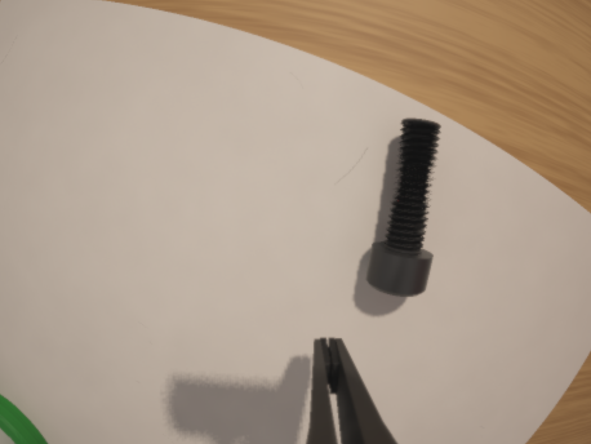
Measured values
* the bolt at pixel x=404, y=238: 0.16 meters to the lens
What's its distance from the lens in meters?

0.16

